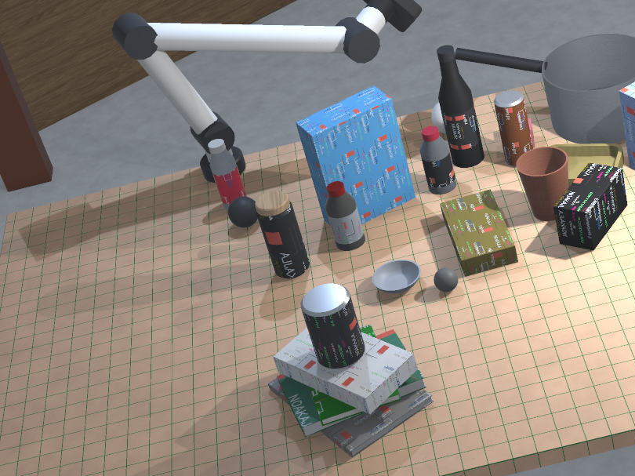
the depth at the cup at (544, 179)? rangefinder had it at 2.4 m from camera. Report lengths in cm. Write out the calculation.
Depth = 240.0 cm (from the question)
There's nothing to calculate: the depth is 240.0 cm.
